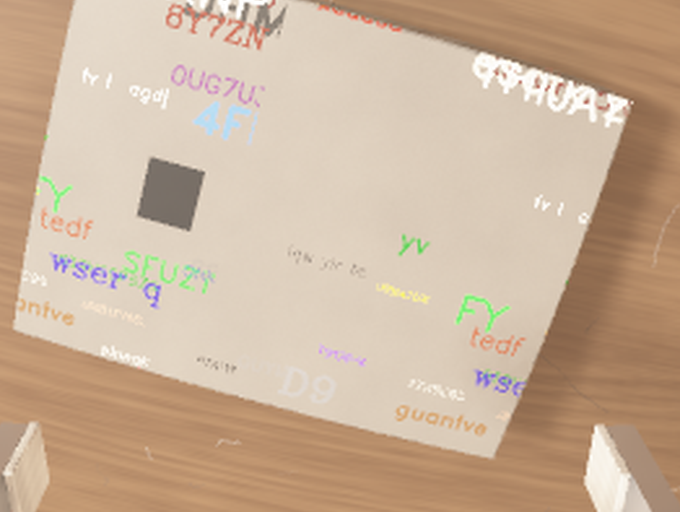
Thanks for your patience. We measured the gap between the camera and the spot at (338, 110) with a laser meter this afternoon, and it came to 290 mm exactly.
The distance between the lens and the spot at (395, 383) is 326 mm.
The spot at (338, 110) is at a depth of 290 mm.
